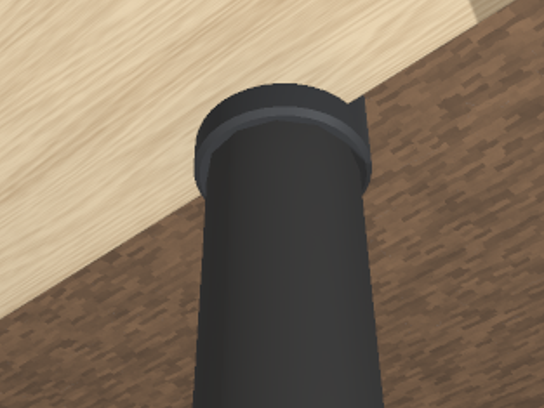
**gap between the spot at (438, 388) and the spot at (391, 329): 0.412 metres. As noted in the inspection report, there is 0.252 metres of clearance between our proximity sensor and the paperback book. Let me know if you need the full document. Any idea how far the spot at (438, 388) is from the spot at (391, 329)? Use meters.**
0.412

